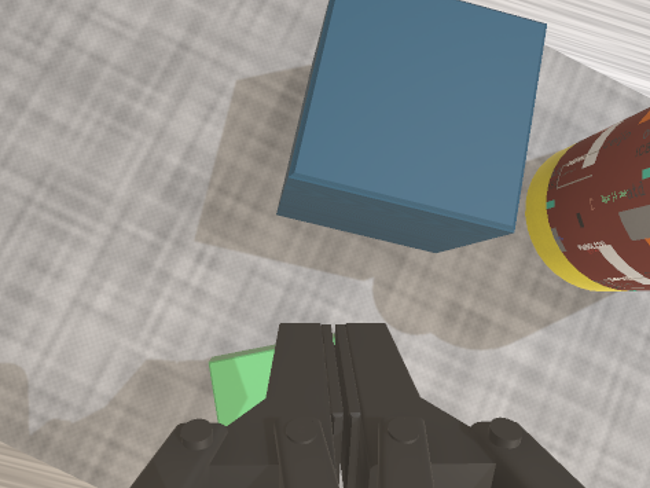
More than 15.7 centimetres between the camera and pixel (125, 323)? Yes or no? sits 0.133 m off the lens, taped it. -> no
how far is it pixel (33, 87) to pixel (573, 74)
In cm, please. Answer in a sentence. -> A straight line from pixel (33, 87) to pixel (573, 74) would be 15.6 centimetres long.
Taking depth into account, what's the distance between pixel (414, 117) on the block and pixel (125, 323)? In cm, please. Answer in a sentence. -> A straight line from pixel (414, 117) on the block to pixel (125, 323) would be 8.8 centimetres long.
